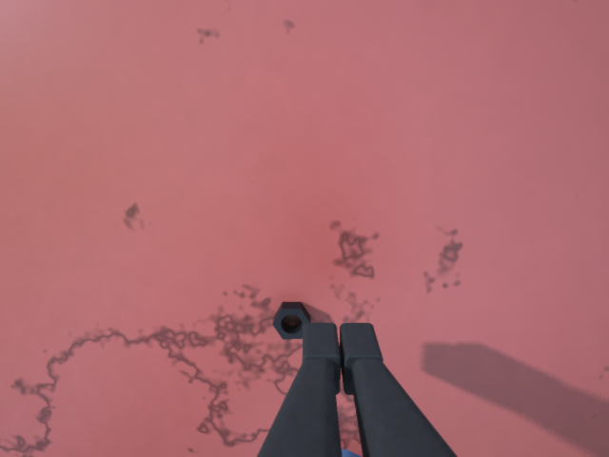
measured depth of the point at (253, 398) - 18.1 cm
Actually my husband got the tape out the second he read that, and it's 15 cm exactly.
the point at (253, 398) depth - 15 cm
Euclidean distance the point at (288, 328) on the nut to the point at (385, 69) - 8.5 cm
